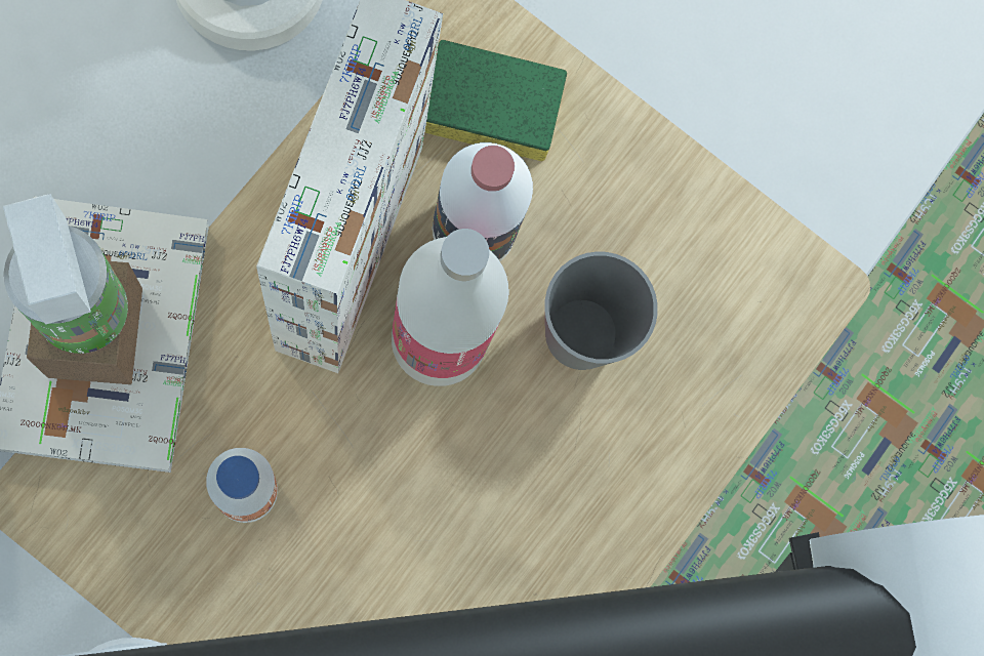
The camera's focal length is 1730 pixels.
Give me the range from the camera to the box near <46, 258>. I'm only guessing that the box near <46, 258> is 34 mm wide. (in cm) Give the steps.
Physical span ≈ 3.5 cm
Edges: (18, 266), (74, 251)
Span in pixels = √((74 − 18)² + (266 − 251)²) = 58 px
Depth = focal length × physical span ÷ span in pixels = 1730 × 3.5 ÷ 58 = 104.4 cm
